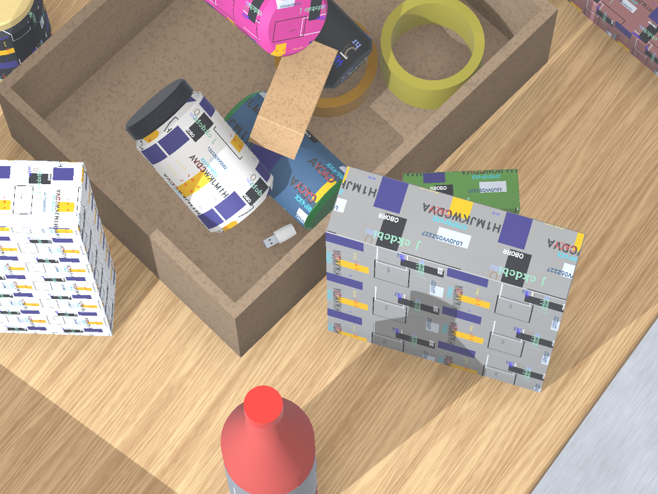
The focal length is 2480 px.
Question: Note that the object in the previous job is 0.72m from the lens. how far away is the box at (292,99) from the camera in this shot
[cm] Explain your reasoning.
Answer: Physical size ≈ 10.4 cm
Edges: (270, 150), (315, 41)
Size in the image = √((315 - 270)² + (150 - 41)²) = 118 px
Distance from the camera = focal length × physical size / size in the image = 2480 × 10.4 / 118 = 218.6 cm
